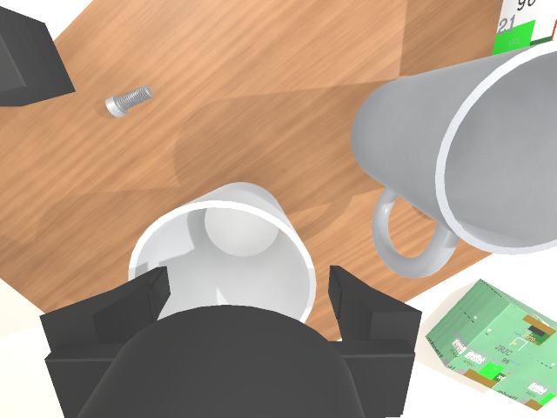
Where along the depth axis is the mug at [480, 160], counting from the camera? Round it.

6 in, roughly.

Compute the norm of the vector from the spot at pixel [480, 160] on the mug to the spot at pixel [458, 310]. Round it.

Just about 6 in.

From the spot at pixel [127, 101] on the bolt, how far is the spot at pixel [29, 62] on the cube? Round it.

Roughly 2 in.

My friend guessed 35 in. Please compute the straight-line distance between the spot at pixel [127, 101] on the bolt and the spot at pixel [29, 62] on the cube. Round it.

My estimate is 2 in.

